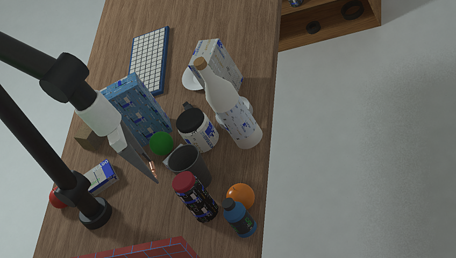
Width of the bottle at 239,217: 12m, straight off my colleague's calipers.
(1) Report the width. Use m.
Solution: I think there's been a mix-up: it looks like 0.05m, not 12m.
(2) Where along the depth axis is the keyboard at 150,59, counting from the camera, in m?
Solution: ~2.74m
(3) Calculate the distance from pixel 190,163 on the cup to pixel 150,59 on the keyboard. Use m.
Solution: ~0.55m
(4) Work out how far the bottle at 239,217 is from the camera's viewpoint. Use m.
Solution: ~2.07m
